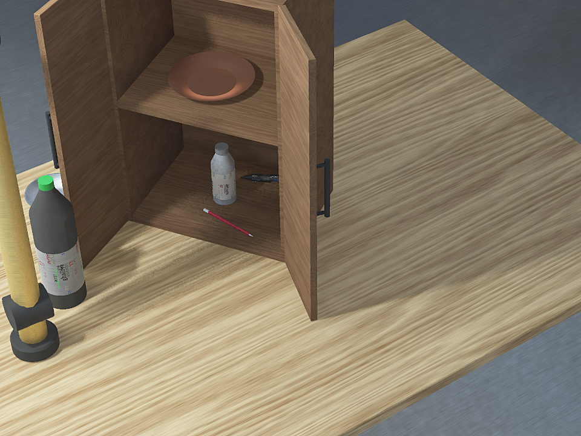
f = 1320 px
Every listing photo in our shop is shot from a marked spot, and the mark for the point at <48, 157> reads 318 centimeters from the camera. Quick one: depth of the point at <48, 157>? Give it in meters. 3.18 m.
